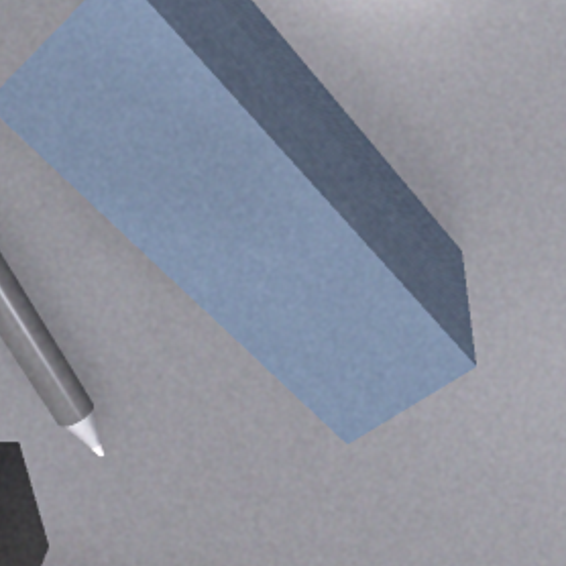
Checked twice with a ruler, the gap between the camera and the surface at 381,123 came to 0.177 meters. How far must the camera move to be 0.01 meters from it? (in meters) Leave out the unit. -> 0.167
